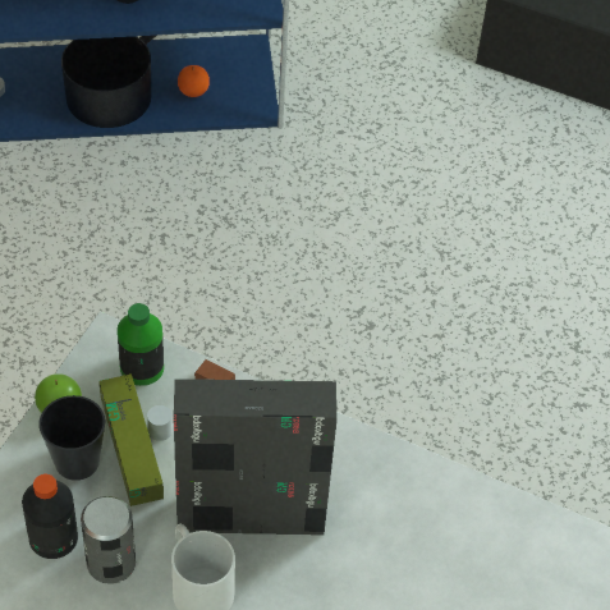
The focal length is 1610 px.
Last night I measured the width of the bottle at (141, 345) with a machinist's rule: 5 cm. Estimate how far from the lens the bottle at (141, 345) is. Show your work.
Real size ~ 5.0 cm (your figure)
Edges: (118, 344), (163, 344)
Size in the image = 163 - 118 = 45 px
Distance from the camera = focal length * real size / size in the image = 1610 * 5.0 / 45 = 178.9 cm
